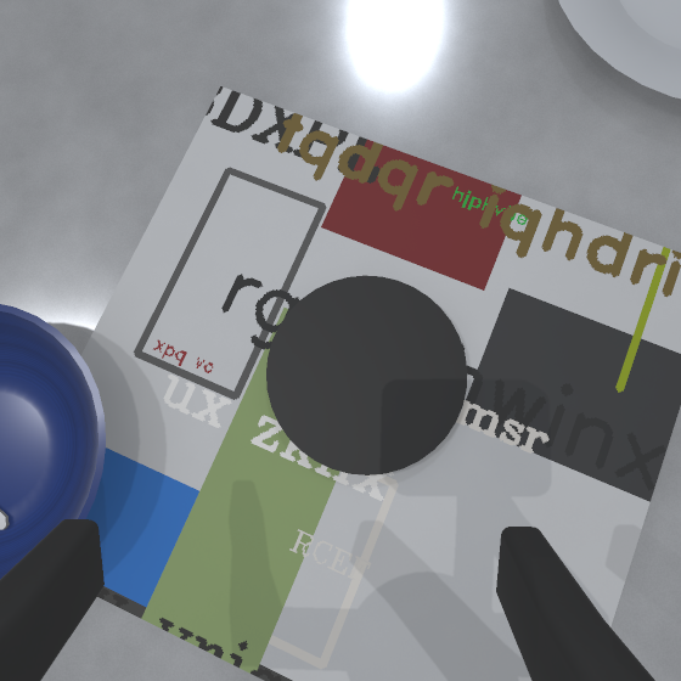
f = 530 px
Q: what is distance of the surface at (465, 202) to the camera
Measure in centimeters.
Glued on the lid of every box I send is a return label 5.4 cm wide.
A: 25.6 cm.
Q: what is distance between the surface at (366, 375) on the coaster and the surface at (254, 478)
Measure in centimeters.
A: 6.7 cm.
